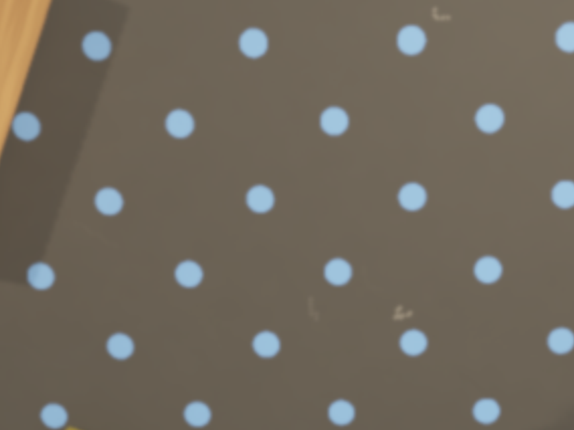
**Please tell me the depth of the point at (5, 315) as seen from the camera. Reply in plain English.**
Maybe 0.188 metres.

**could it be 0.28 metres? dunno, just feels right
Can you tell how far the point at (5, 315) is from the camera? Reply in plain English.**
The camera is 0.188 metres from the point at (5, 315).

